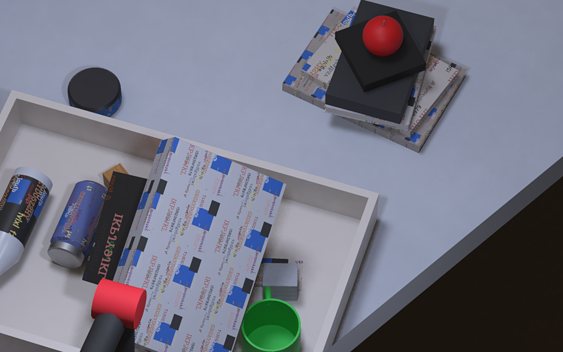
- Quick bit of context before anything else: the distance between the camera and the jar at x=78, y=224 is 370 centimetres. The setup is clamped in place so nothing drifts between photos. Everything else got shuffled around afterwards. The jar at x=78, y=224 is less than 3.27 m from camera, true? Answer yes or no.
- No.
